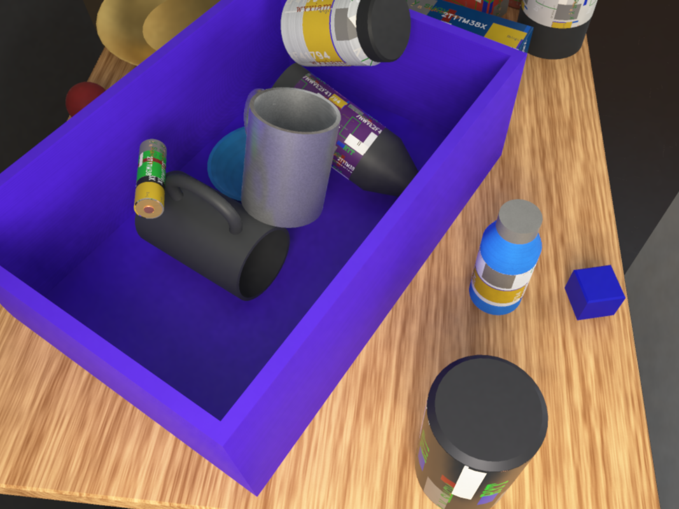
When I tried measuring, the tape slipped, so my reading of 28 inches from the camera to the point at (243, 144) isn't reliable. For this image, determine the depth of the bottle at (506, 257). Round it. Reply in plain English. 17 inches or so.
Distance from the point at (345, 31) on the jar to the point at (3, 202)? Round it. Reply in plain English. I get 11 inches.
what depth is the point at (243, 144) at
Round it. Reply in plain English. 23 inches.
